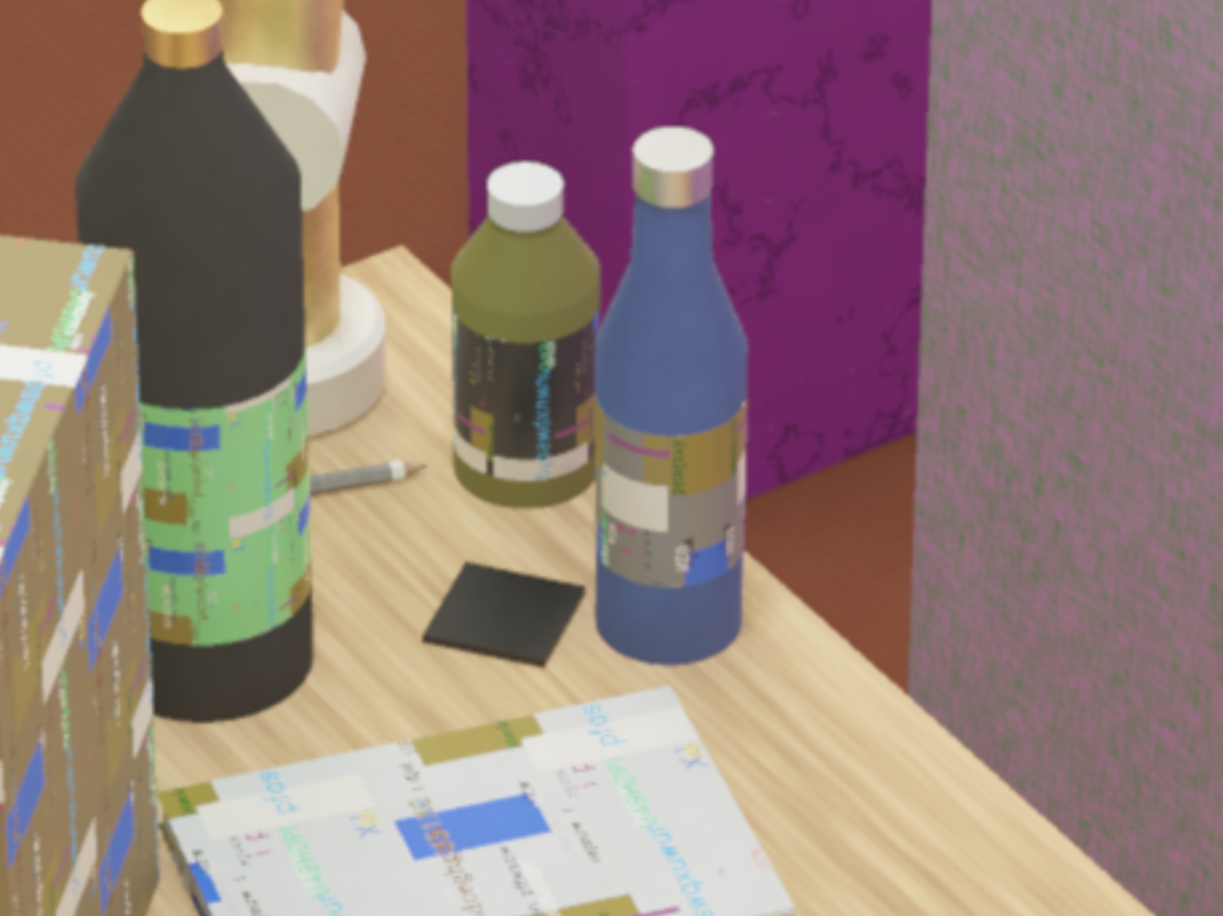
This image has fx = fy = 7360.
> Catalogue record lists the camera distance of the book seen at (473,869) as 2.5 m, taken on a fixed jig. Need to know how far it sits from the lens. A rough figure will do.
2.5 m
